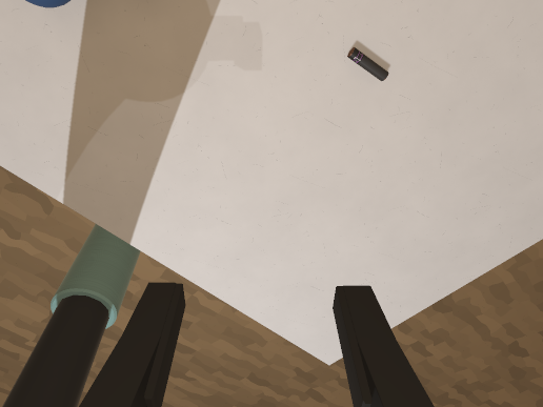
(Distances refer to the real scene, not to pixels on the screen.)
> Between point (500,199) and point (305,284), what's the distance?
It's about 27.1 centimetres.
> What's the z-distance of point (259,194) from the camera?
It's roughly 43.7 centimetres from the lens.
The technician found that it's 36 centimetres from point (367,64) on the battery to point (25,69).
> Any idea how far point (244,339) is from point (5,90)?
It comes to 187.5 centimetres.
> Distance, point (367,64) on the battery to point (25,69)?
That's given as 36 centimetres.
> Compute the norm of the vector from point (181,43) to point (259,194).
I get 20.1 centimetres.
